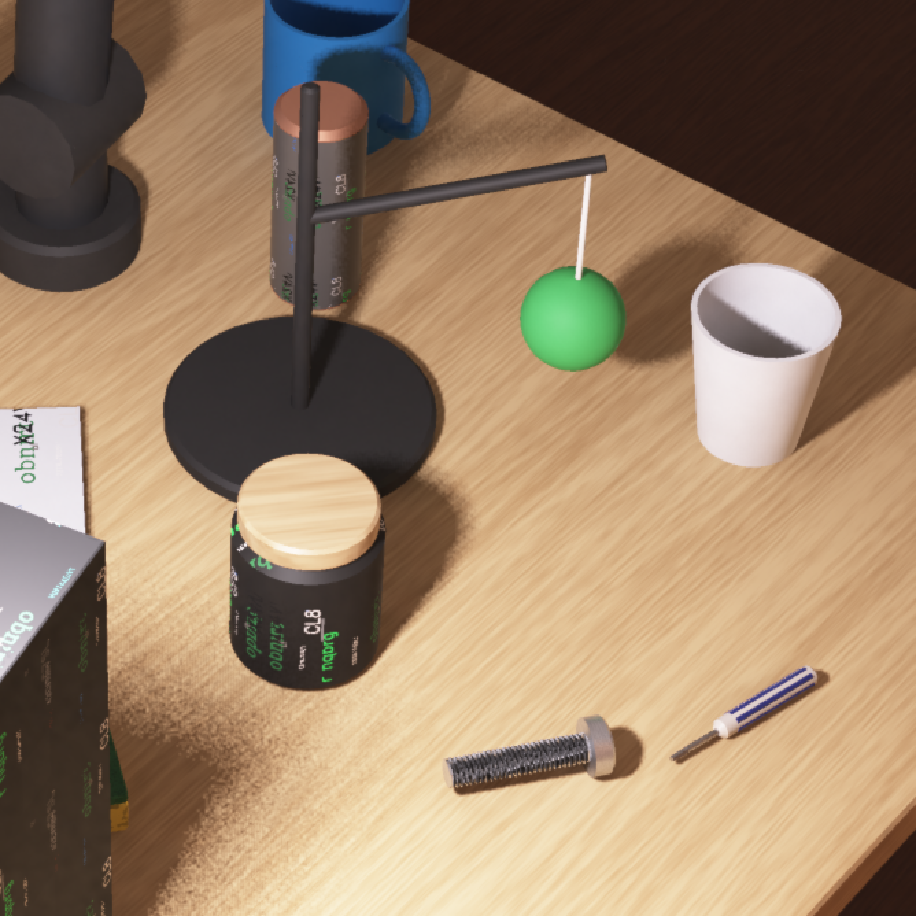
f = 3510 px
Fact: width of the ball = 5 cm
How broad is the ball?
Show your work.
True size ≈ 5.0 cm (as stated)
There's nothing to calculate: the width is 5.0 cm.
